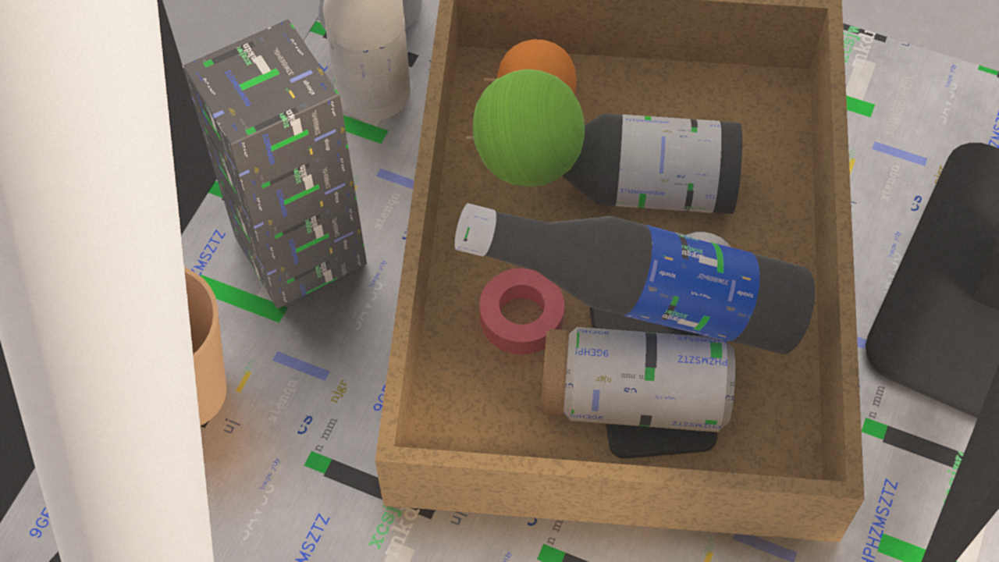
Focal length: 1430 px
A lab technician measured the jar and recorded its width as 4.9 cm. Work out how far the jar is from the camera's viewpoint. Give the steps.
Real size = 4.9 cm (from the question)
Endpoints: (635, 425), (642, 332)
Apparent size = √((642 − 635)² + (425 − 332)²) = 93 px
Distance = focal length × real size ÷ apparent size = 1430 × 4.9 ÷ 93 = 75.3 cm
